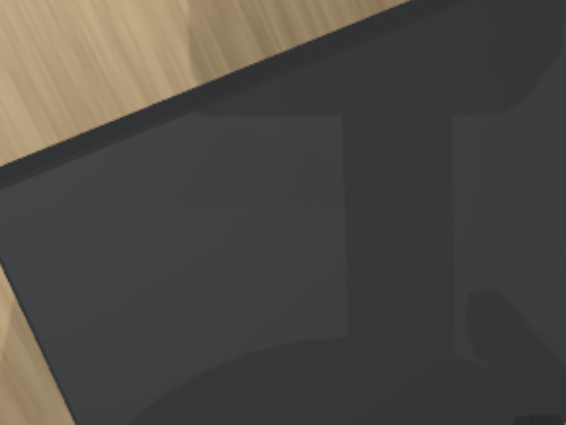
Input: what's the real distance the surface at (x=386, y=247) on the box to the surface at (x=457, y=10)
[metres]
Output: That's roughly 0.04 meters.
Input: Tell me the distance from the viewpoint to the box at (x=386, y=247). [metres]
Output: The box at (x=386, y=247) sits about 0.165 meters away.
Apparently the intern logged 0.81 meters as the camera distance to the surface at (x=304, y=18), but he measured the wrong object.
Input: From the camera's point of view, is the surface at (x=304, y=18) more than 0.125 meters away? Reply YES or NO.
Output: YES
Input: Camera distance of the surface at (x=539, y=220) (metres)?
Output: The surface at (x=539, y=220) sits about 0.168 meters away.
